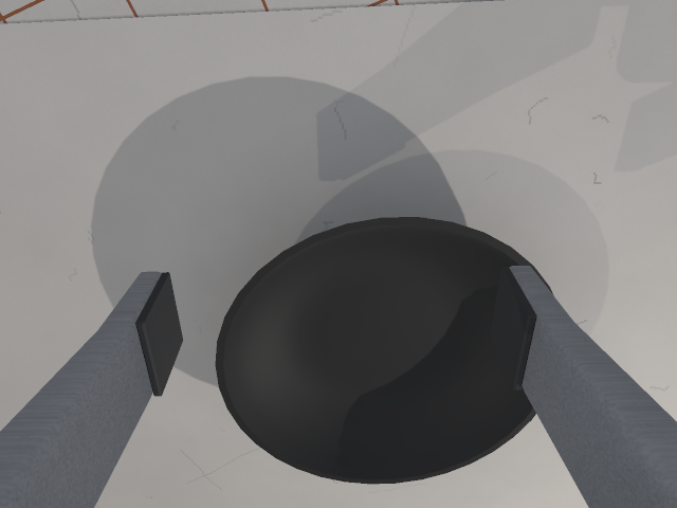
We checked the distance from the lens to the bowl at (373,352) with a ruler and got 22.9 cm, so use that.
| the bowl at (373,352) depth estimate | 22.9 cm |
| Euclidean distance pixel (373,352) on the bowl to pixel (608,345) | 10.8 cm |
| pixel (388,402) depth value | 24.3 cm |
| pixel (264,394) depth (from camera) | 22.4 cm |
